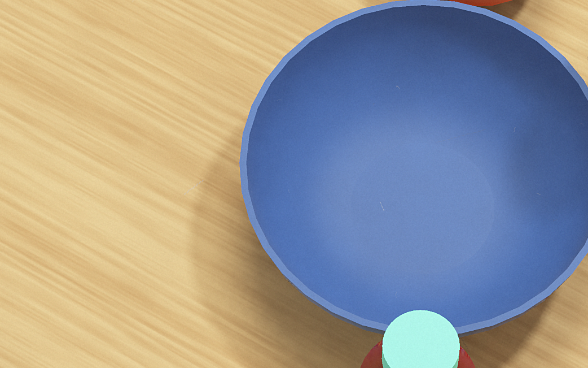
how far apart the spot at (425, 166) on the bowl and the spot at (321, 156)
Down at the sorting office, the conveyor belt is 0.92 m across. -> approximately 0.05 m
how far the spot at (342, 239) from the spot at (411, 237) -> approximately 0.03 m
